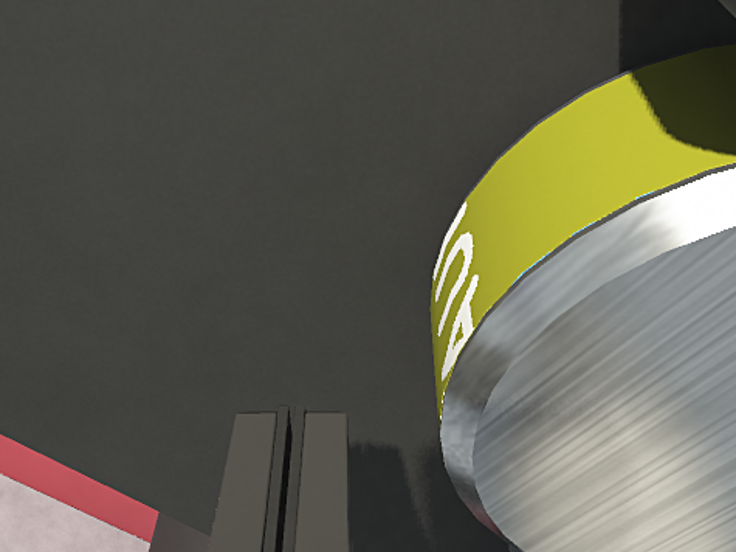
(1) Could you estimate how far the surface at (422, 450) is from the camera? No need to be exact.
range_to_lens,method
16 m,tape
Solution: Roughly 16 cm. The 16 m figure must have the wrong number or unit.
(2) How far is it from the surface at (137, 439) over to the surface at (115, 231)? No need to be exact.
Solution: 5 cm
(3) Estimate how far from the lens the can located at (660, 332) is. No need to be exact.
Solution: 9 cm
